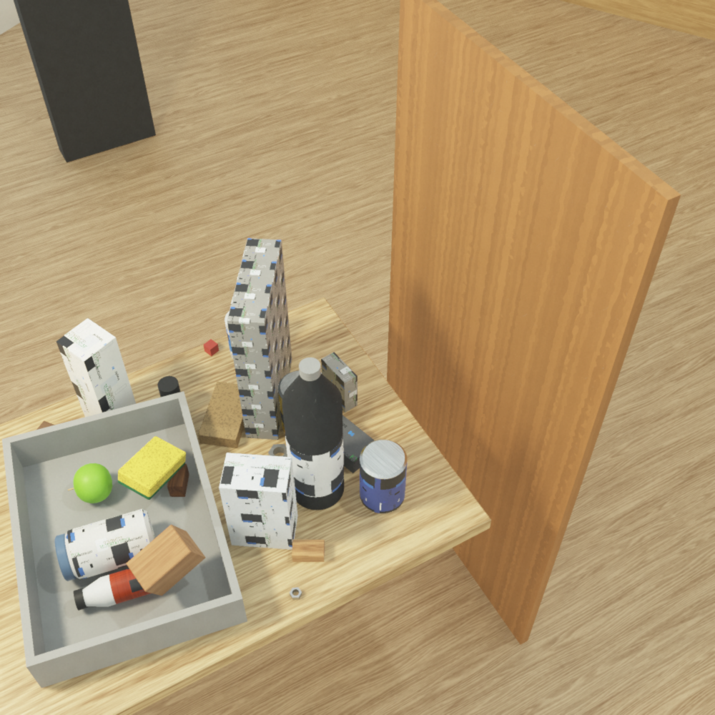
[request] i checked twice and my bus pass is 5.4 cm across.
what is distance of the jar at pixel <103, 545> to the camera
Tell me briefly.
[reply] Approximately 132 cm.
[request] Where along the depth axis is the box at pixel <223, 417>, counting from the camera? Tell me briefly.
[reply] Roughly 154 cm.
